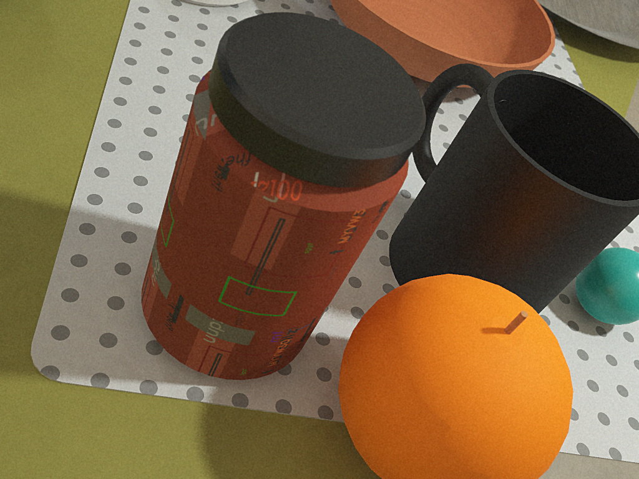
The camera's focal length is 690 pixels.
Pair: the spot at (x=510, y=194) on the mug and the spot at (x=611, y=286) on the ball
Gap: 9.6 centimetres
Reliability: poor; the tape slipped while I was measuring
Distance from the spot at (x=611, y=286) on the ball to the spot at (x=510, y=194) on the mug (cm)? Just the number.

10.6

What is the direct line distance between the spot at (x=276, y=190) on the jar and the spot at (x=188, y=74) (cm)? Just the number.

21.3

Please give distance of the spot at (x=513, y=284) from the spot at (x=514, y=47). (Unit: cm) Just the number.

25.6

